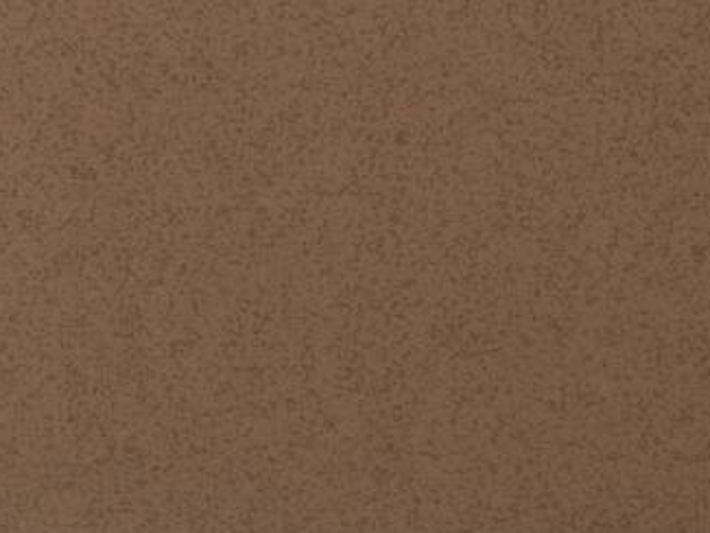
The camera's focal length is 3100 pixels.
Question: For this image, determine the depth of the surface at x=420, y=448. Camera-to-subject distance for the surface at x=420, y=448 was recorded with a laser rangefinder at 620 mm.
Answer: 620 mm.

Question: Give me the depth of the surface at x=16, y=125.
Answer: 598 mm.

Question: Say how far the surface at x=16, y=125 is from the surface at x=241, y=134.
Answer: 44 mm.

